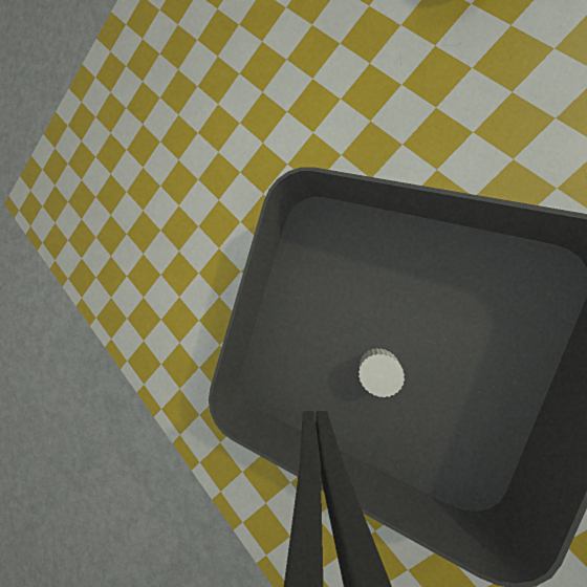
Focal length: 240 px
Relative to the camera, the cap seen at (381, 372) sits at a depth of 188 mm.
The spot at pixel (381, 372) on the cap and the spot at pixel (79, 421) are 2227 mm apart.
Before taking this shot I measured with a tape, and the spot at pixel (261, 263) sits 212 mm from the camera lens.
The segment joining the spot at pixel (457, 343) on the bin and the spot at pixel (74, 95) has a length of 549 mm.
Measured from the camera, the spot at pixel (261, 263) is 212 mm away.
